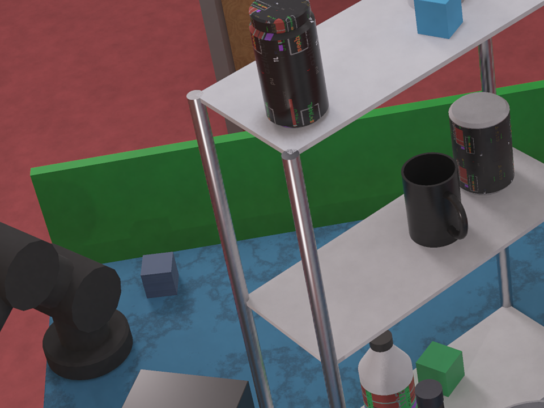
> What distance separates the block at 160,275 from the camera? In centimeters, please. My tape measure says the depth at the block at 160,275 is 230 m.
It looks closer to 226cm, so I'd double-check that 230 m.
